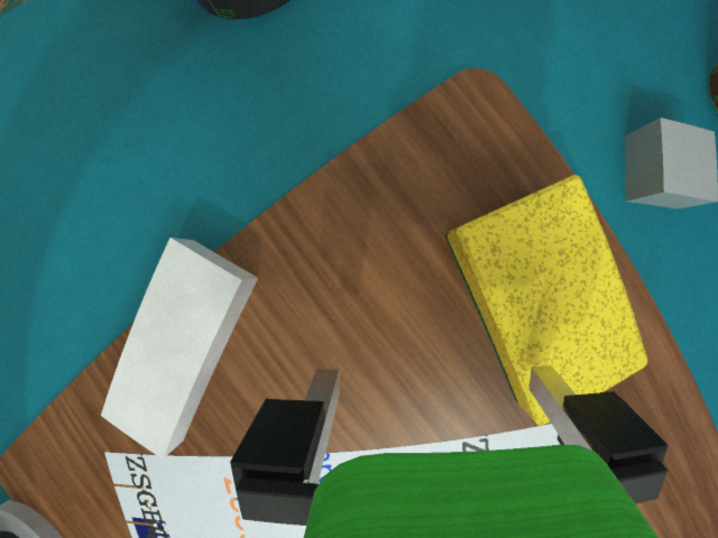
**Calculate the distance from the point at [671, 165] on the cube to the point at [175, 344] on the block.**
approximately 24.7 centimeters

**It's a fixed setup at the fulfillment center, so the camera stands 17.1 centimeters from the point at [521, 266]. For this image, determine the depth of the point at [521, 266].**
17.1 centimeters

